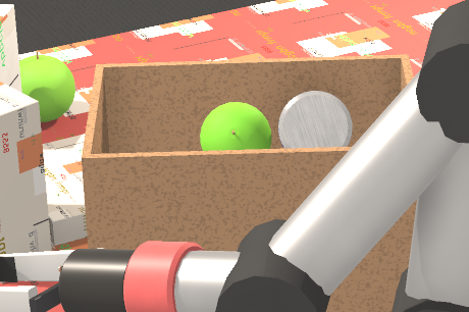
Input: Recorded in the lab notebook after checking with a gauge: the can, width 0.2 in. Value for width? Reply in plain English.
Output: 0.2 in can't be right. It looks like about 0.2 ft.
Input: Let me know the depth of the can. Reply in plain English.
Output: The can sits about 5.3 ft away.
